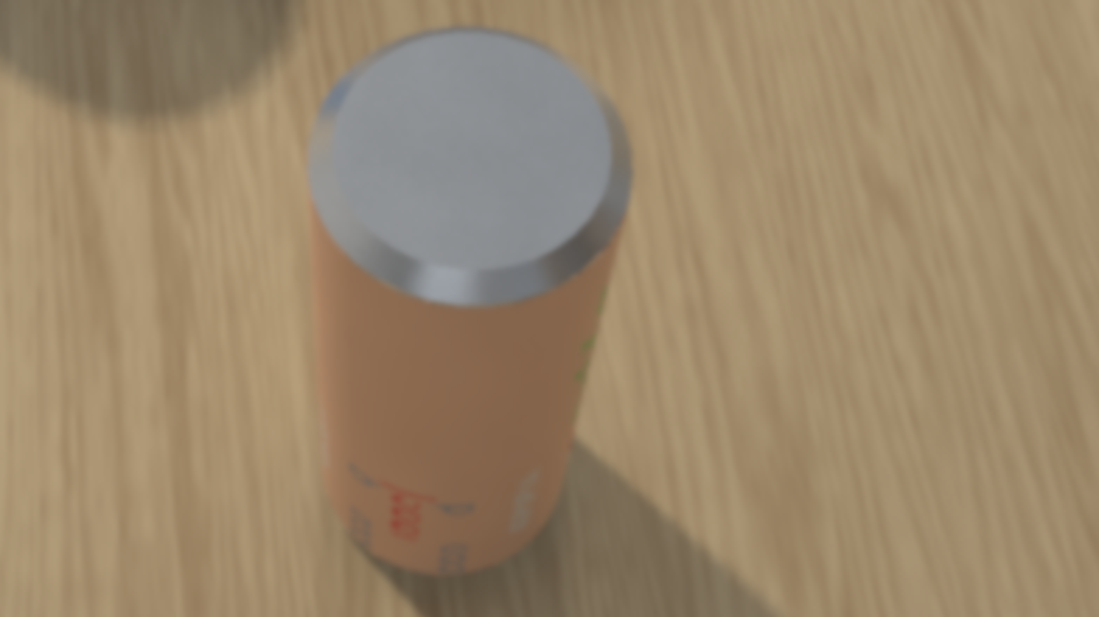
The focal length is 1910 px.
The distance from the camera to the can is 29.7 cm.
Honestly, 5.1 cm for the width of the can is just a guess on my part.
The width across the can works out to 4.9 cm.
